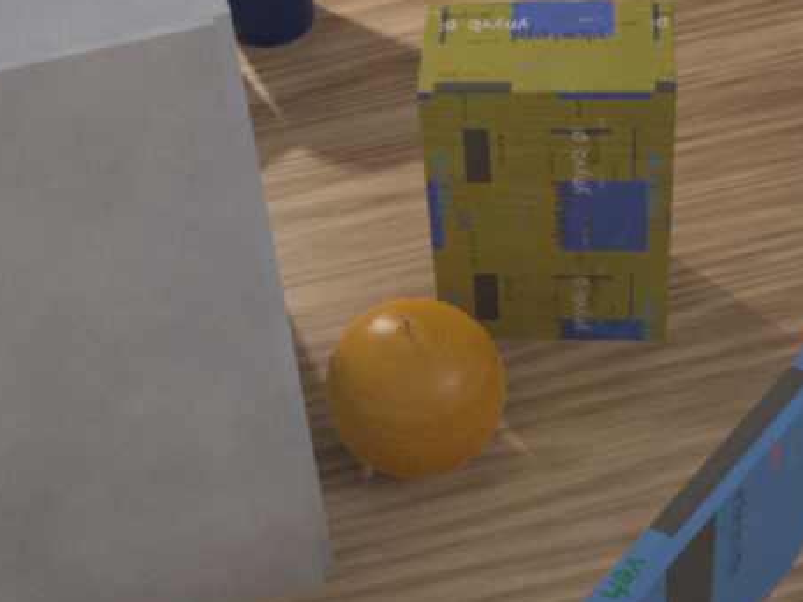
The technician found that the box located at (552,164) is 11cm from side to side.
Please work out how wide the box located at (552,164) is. 11cm.
